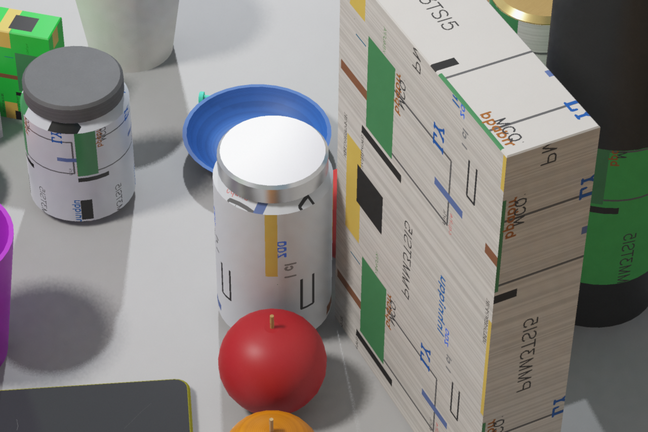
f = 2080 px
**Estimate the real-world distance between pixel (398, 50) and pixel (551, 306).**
about 0.16 metres

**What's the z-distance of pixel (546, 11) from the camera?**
about 1.44 metres

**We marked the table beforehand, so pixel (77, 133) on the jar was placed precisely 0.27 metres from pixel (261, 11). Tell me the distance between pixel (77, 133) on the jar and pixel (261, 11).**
0.27 metres

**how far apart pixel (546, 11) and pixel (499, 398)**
about 0.34 metres

